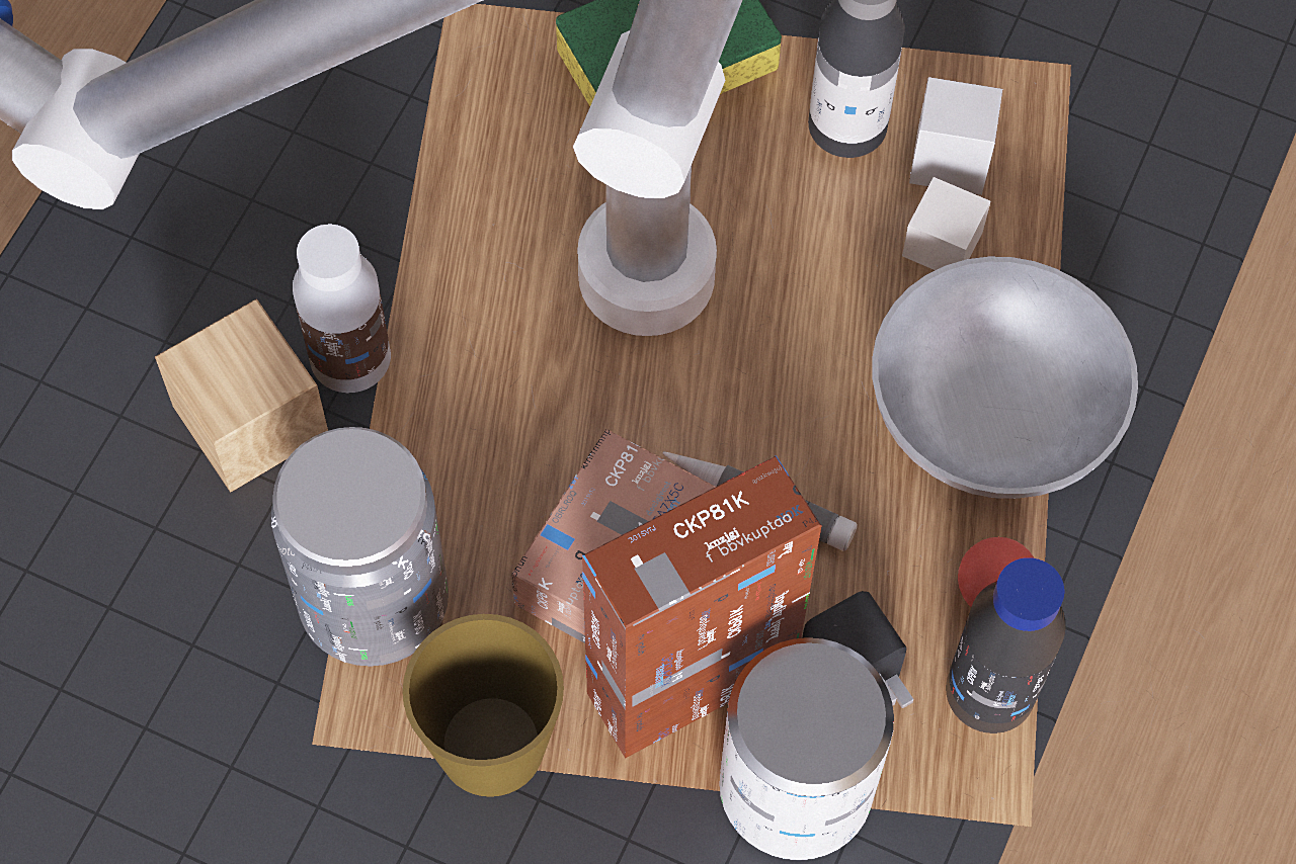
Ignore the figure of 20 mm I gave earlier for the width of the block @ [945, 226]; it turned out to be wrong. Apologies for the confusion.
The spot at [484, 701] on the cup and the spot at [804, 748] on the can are 191 mm apart.
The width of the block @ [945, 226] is 36 mm.
